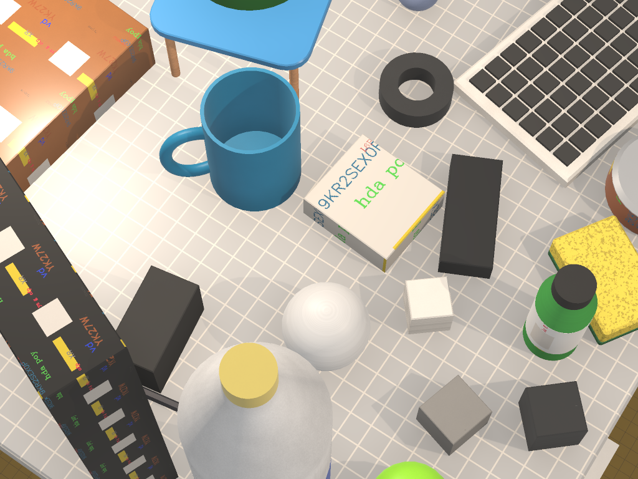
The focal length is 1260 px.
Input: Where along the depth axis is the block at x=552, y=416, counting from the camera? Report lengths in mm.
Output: 911
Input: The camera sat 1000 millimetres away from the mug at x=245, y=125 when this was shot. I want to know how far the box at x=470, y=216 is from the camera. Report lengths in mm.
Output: 960
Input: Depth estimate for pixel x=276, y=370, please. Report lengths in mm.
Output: 616
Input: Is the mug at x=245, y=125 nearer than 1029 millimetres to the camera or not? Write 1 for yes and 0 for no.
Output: 1
